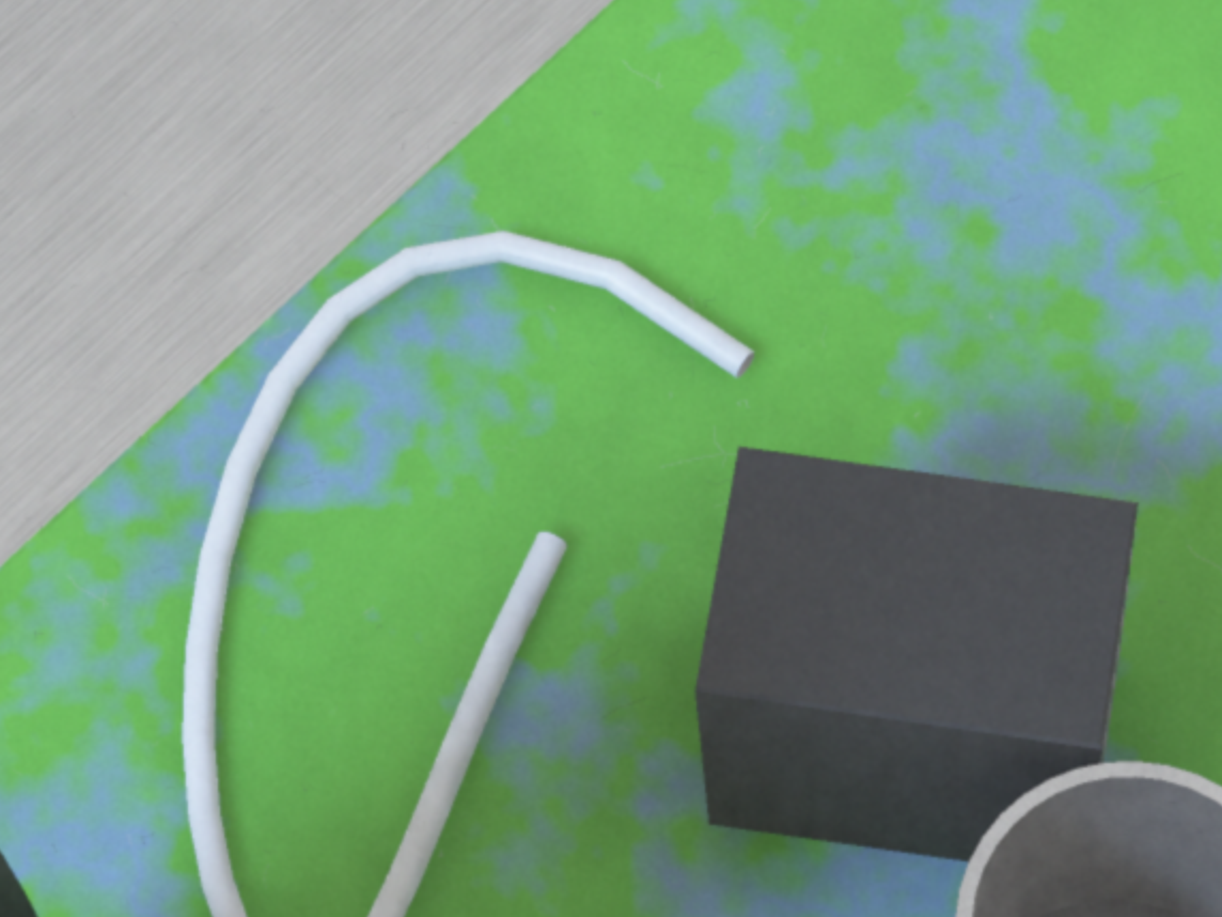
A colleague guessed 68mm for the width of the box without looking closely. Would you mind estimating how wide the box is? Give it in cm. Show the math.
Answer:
Distance ≈ 98.2 cm
Endpoints: (705, 632), (1113, 690)
Size in the image = sqrt((1113 - 705)^2 + (690 - 632)^2) = 412 px
Focal length ≈ 5030 px
Physical size = distance * size in the image / focal length = 98.2 * 412 / 5030 = 8.0 cm
